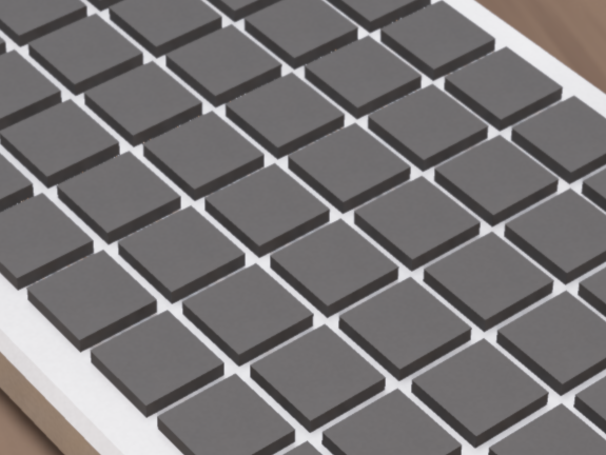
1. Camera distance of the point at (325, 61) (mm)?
435 millimeters
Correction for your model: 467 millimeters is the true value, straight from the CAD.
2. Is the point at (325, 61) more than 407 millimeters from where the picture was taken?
Yep
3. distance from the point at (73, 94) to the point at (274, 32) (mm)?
45 millimeters
